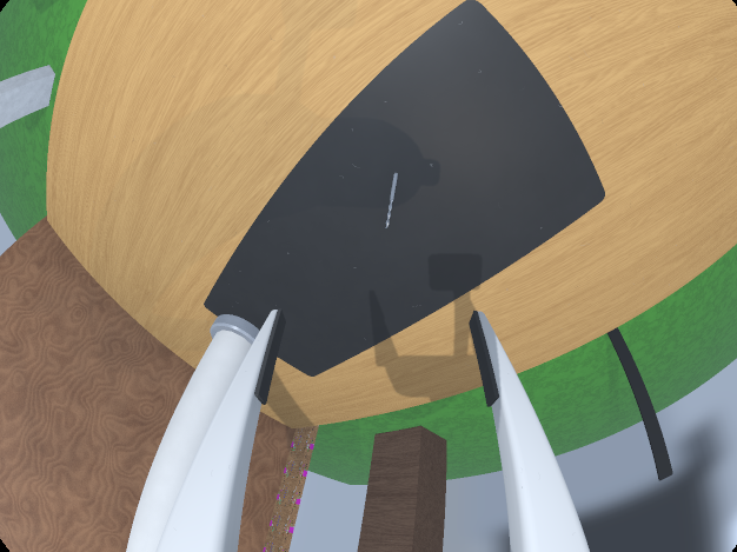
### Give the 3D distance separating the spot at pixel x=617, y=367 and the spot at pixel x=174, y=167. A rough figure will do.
approximately 257 cm

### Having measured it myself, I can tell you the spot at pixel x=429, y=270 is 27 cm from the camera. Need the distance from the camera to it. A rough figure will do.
27 cm

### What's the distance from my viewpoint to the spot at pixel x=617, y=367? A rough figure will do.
approximately 146 cm

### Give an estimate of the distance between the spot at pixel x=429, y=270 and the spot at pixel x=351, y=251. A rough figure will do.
approximately 8 cm

